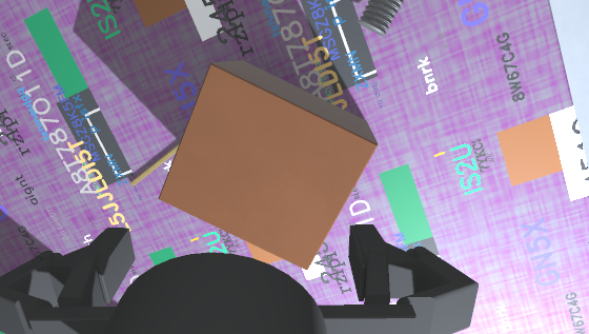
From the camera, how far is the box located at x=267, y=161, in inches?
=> About 8.7 inches.
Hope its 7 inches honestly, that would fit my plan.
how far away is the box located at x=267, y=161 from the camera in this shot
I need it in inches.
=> About 8.7 inches.
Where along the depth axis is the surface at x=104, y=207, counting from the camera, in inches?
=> About 13 inches.
